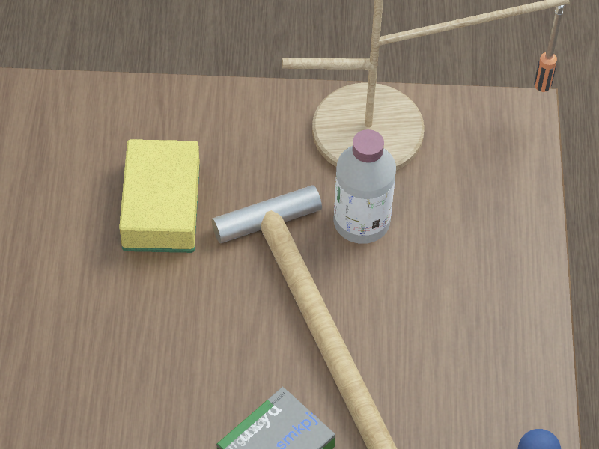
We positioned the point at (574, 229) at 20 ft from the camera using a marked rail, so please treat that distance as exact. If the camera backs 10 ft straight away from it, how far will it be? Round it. 30 ft
